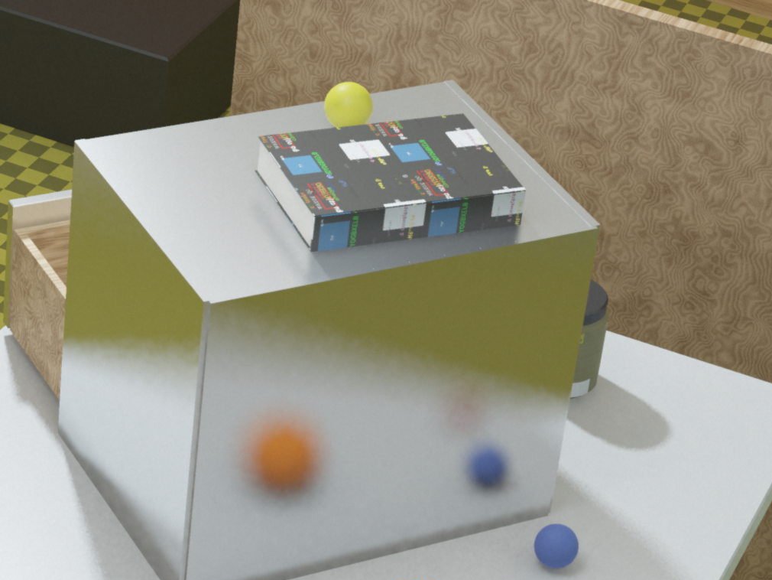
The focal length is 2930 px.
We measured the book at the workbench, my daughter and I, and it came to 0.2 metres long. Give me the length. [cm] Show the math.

Real size ≈ 20.0 cm (given)
Answer: 20.0 cm
